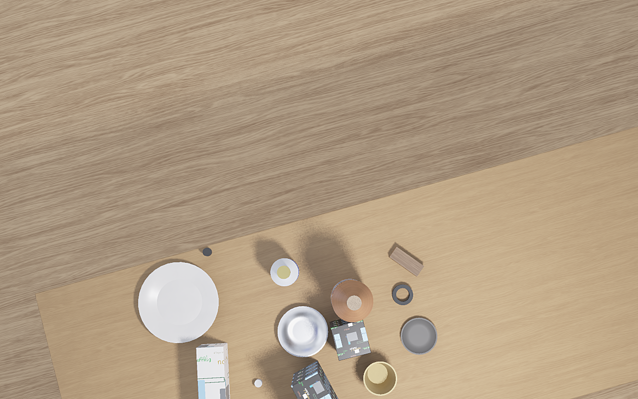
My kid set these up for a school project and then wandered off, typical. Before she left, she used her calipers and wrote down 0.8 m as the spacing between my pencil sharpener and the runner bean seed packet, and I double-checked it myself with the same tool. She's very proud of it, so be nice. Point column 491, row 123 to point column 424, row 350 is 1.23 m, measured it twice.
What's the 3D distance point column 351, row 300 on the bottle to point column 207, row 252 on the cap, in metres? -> 0.45 m
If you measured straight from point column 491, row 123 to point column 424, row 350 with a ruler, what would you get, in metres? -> 1.23 m
